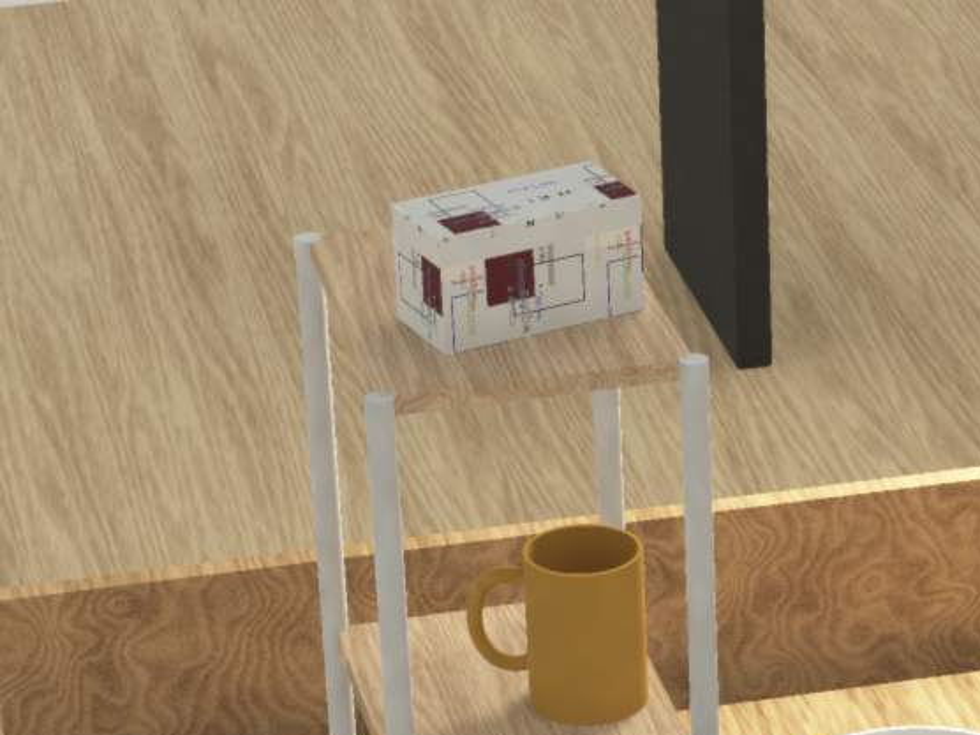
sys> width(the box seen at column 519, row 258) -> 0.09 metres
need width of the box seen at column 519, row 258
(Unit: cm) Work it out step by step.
True span: about 9.0 cm (as stated)
There's nothing to calculate: the width is 9.0 cm.
